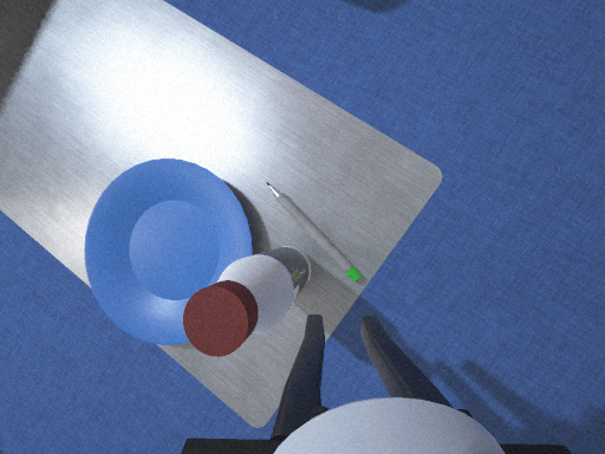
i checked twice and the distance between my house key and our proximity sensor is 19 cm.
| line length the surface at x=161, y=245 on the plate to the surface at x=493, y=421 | 35.2 cm |
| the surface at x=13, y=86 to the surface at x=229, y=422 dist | 46.2 cm |
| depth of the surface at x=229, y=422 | 26.2 cm |
